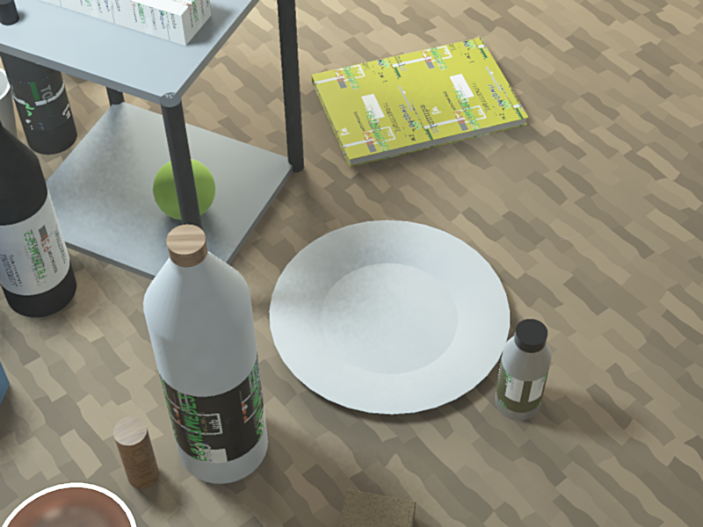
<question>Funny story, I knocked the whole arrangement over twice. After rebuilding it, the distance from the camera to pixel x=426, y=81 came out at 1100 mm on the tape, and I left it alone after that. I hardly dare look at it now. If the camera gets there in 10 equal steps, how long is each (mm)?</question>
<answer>110 mm</answer>
